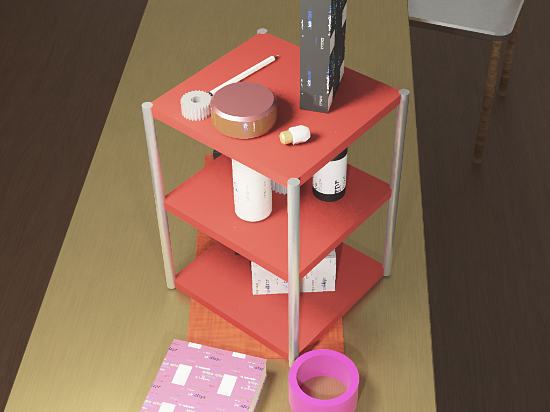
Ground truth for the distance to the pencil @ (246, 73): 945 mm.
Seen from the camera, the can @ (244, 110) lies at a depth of 861 mm.
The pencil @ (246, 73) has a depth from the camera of 945 mm.
